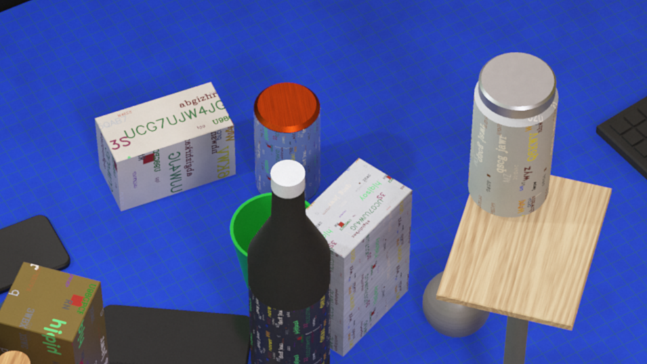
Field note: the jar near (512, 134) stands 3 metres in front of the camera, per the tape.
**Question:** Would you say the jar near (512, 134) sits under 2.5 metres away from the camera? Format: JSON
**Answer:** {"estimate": false}

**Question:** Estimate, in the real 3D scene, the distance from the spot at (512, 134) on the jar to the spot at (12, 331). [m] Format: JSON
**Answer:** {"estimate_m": 0.67}

